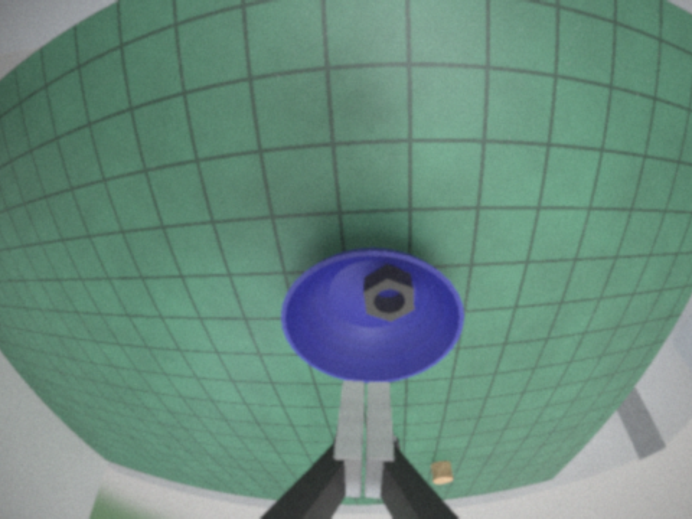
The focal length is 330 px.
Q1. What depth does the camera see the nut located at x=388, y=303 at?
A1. The distance between the lens and the nut located at x=388, y=303 is 229 mm.

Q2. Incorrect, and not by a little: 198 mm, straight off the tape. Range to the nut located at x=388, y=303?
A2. The camera sees the nut located at x=388, y=303 at a depth of 198 mm.

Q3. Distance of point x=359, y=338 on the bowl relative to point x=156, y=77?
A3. The straight-line distance between point x=359, y=338 on the bowl and point x=156, y=77 is 203 mm.

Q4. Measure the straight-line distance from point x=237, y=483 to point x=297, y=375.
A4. Straight-line distance, point x=237, y=483 to point x=297, y=375: 375 mm.

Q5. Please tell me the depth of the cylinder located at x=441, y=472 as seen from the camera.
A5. Measured from the camera, the cylinder located at x=441, y=472 is 343 mm away.

